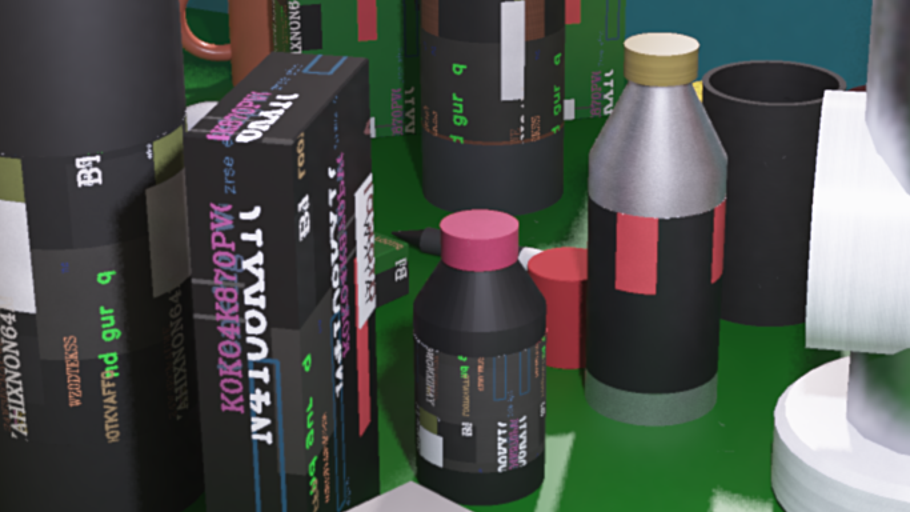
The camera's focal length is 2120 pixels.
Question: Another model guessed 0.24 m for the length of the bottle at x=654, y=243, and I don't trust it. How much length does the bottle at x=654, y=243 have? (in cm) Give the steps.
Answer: Distance ≈ 87.8 cm
Edges: (648, 424), (662, 34)
Apparent size = √((662 − 648)² + (424 − 34)²) = 390 px
Physical size = distance × apparent size / focal length = 87.8 × 390 / 2120 = 16.2 cm
